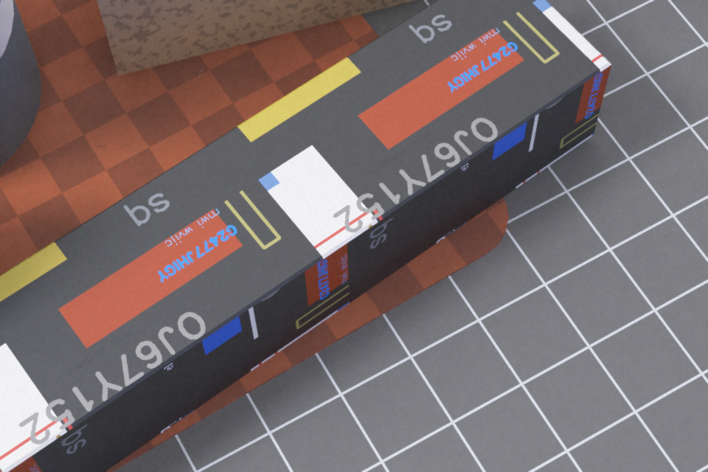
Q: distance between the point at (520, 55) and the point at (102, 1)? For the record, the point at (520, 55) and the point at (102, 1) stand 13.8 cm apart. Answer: 13.8 cm.
